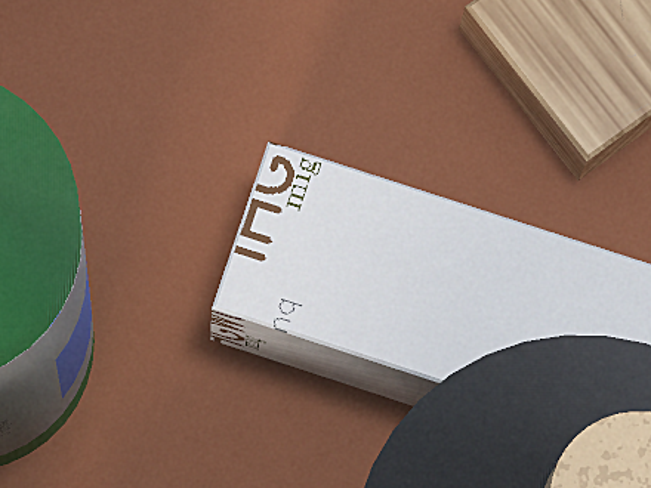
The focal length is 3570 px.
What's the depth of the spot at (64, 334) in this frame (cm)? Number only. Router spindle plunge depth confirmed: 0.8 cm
81.2
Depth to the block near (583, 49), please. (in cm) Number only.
90.6
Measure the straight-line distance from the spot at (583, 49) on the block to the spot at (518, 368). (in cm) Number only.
25.9
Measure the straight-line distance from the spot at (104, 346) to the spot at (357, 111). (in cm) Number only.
9
